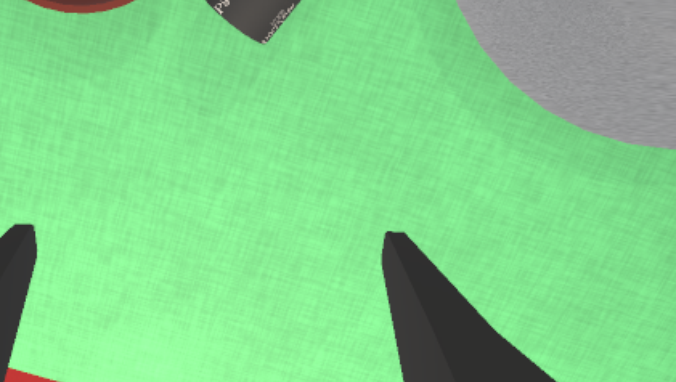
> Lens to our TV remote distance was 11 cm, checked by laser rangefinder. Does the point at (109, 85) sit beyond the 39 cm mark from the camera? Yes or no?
No
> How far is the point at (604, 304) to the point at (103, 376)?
About 24 cm
